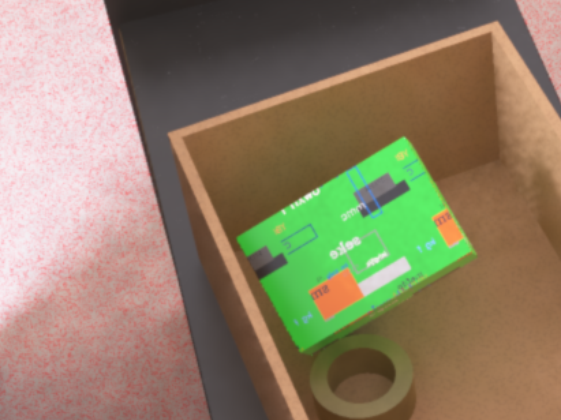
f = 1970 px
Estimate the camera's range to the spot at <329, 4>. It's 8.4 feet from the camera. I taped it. 8.4 feet
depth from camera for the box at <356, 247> 6.8 feet
